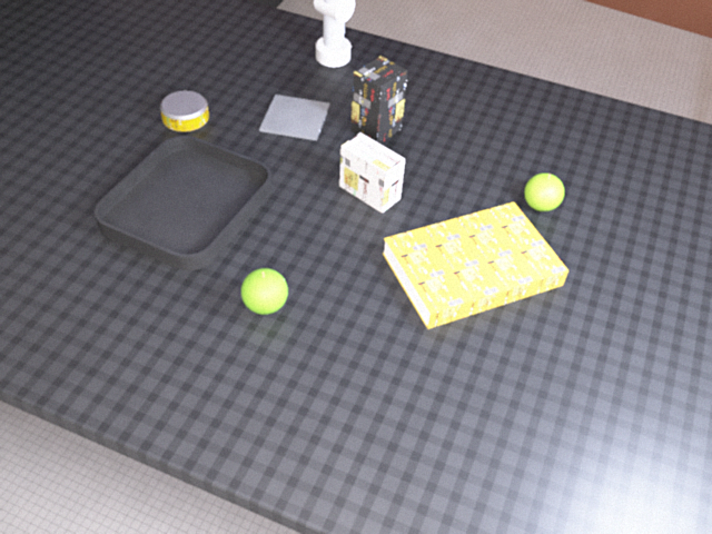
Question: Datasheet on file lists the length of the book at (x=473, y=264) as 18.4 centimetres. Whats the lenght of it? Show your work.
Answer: Actual size ≈ 18.4 cm (your figure)
There's nothing to calculate: the length is 18.4 cm.
